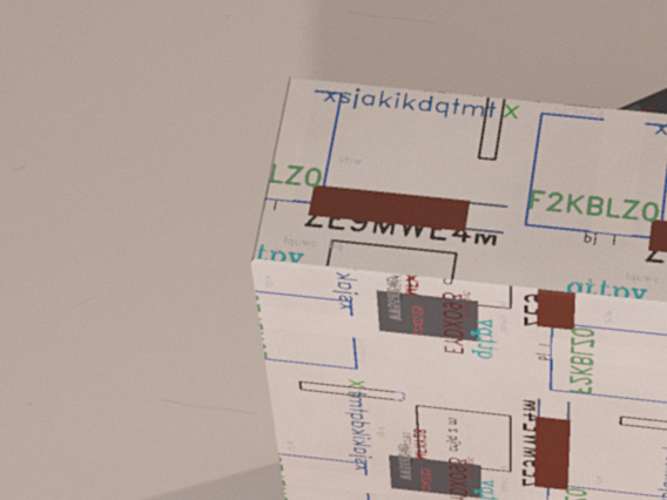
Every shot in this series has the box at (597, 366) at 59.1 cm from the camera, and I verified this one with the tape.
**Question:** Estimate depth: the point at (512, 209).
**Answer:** Approx. 58.1 cm

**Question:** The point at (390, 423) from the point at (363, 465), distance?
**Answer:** Approx. 2.3 cm

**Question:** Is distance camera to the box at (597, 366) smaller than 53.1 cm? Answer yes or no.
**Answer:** No

